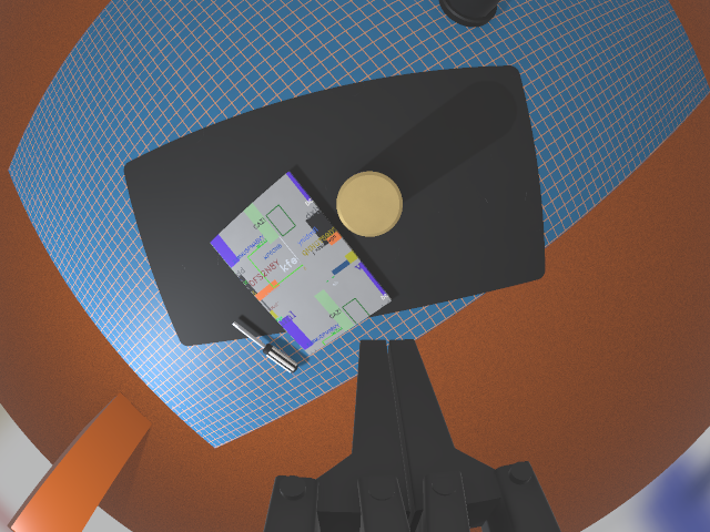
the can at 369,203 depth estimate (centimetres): 34.4
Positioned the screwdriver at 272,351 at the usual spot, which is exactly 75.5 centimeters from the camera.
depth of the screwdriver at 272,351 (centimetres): 75.5
